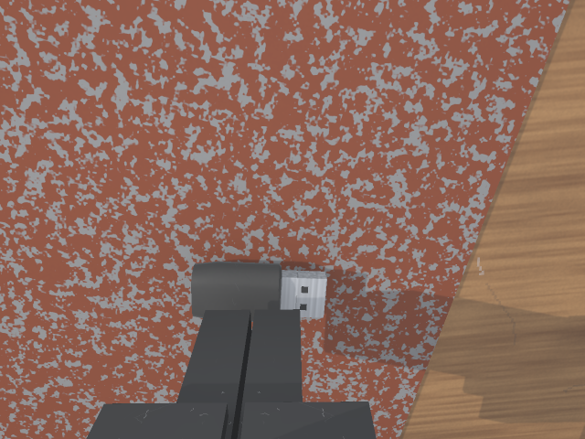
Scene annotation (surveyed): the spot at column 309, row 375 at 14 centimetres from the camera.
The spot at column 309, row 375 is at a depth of 14 centimetres.
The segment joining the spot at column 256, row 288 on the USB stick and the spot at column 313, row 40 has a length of 6.4 centimetres.
